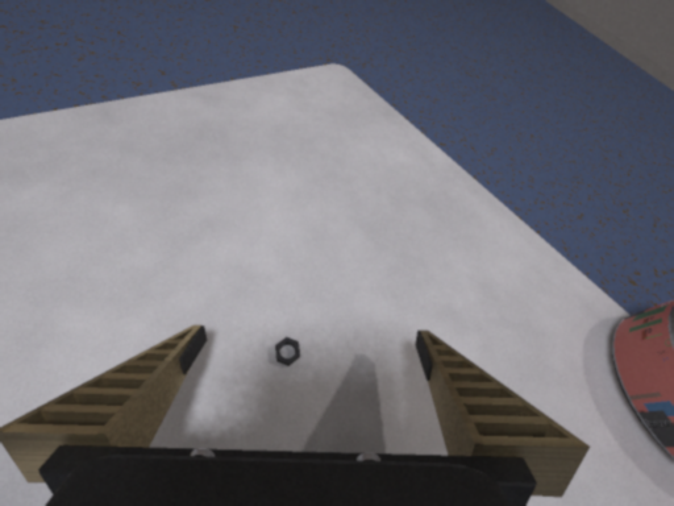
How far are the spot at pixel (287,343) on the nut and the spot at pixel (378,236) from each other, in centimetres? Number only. 7.8
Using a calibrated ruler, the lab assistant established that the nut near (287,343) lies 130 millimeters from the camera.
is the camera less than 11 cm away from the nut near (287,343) No.
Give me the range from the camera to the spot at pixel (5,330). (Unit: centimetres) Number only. 11.6
